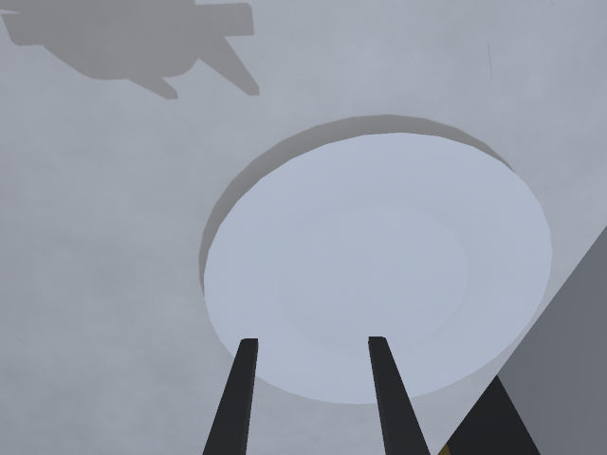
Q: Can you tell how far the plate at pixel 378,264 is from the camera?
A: 11.7 inches
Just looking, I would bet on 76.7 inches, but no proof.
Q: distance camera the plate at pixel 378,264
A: 11.7 inches
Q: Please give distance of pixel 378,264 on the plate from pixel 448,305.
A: 3 inches
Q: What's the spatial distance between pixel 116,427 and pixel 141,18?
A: 15.9 inches
